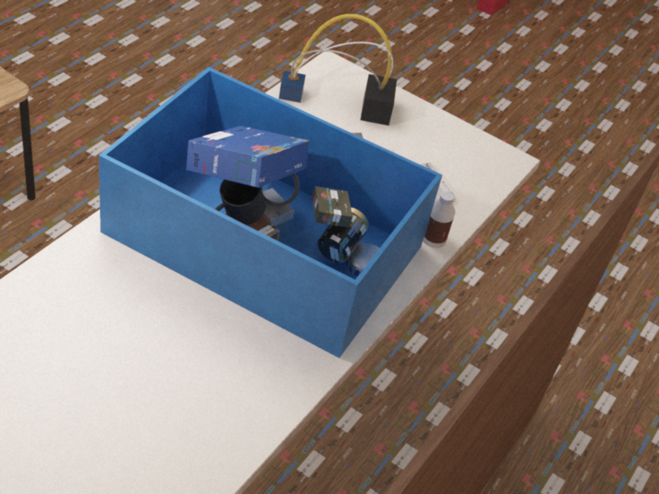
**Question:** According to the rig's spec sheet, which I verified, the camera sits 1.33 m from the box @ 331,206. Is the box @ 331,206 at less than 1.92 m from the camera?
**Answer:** Yes.

